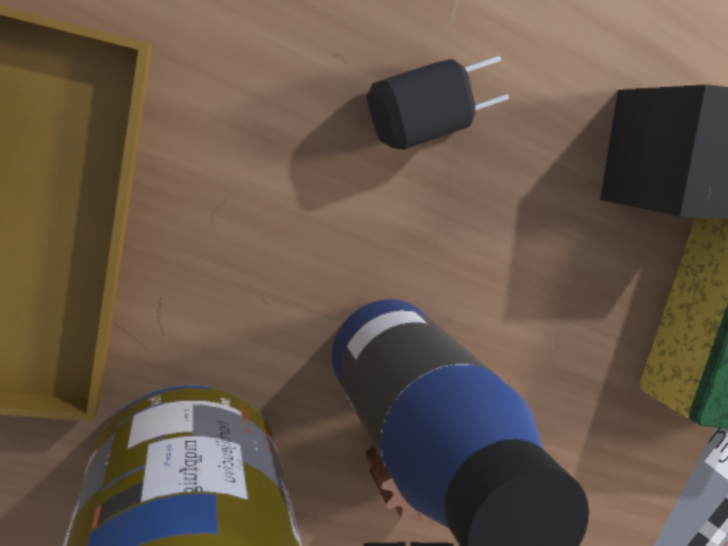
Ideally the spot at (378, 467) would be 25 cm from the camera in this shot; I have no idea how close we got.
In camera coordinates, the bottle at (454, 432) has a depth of 15 cm.
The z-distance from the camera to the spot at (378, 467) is 23 cm.
